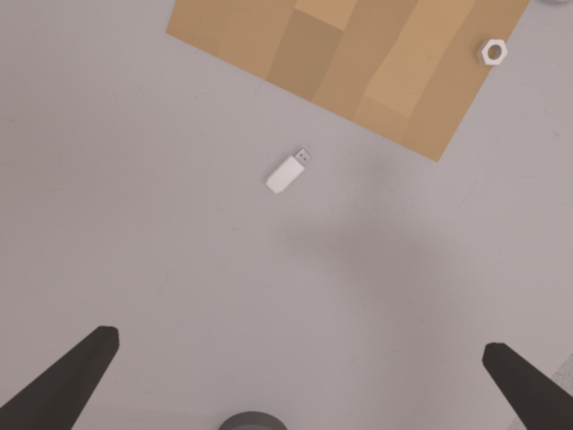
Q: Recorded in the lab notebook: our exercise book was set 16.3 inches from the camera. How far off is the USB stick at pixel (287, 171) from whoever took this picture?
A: 14.3 inches
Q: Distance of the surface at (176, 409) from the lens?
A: 17.9 inches
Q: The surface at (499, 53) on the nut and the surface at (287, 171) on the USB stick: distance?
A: 8.2 inches
